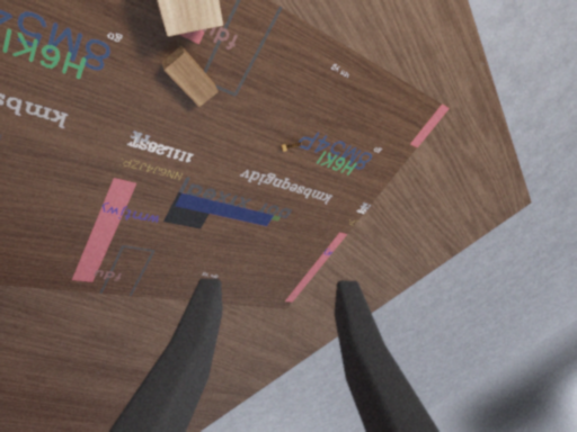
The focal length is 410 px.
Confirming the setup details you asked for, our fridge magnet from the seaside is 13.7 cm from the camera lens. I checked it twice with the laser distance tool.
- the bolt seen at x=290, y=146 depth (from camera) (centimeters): 39.6
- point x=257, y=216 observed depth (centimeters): 45
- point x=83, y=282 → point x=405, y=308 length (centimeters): 233.3
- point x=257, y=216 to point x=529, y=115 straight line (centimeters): 167.8
